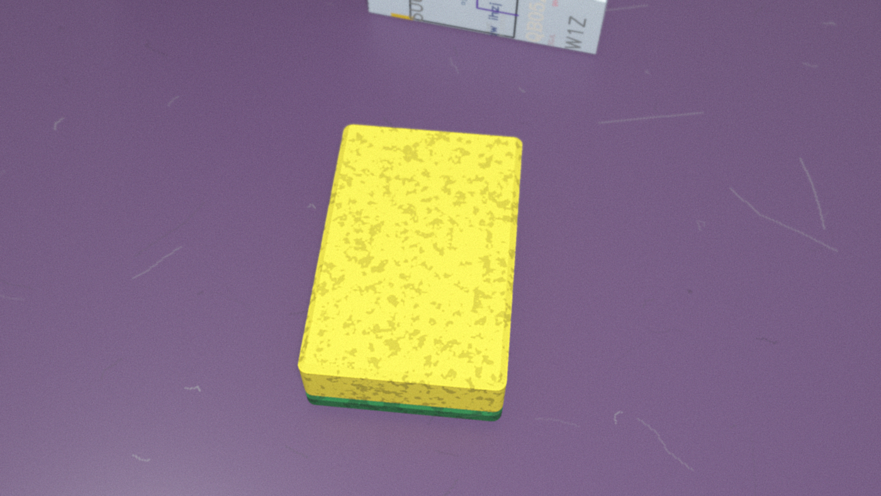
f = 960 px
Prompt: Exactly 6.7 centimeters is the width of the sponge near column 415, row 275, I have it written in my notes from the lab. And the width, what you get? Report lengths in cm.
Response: 6.7 cm

